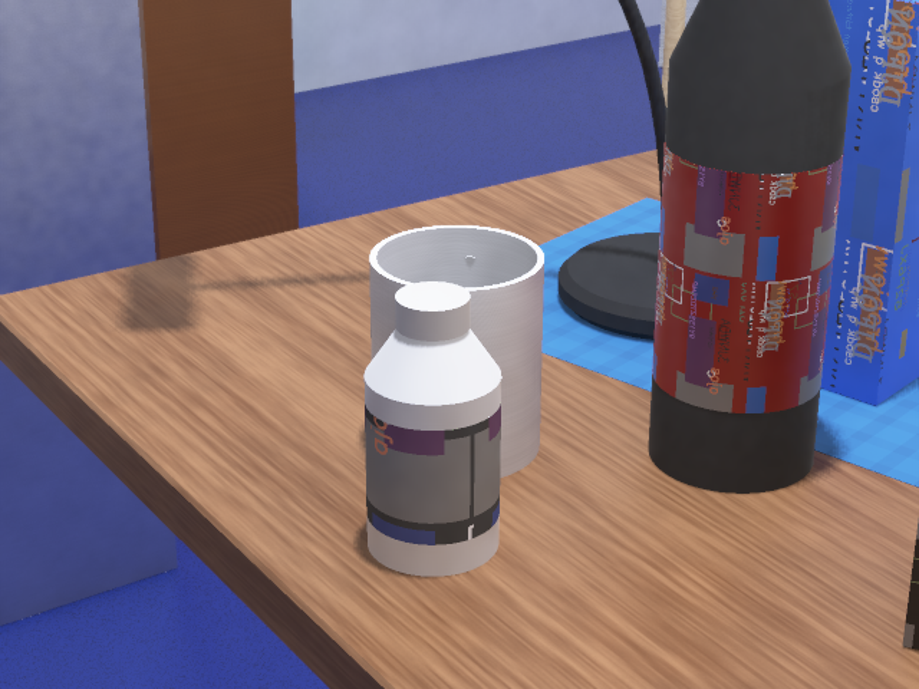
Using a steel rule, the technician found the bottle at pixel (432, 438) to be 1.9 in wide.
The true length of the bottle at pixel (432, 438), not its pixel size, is 4.2 in.
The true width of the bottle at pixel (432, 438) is 1.9 in.
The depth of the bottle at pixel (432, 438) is 25.3 in.
